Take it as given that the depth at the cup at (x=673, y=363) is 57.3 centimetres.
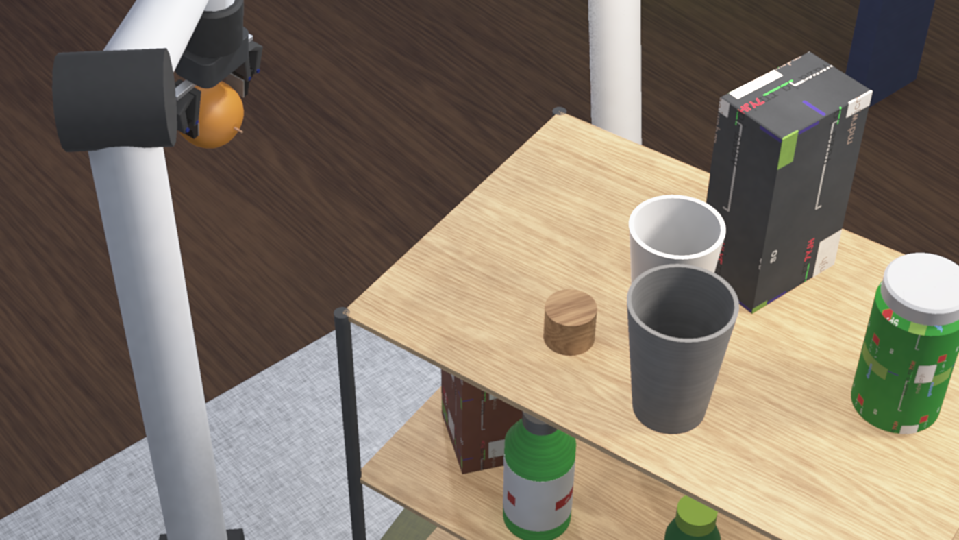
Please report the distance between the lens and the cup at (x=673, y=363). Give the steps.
Distance from the camera ≈ 57.3 cm (from the question)
No estimate is needed, so the answer is 57.3 cm.
